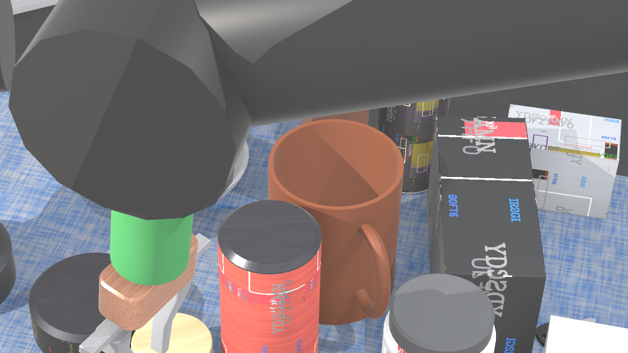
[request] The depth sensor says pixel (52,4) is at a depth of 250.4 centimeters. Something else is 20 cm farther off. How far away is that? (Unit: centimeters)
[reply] 270.4 cm
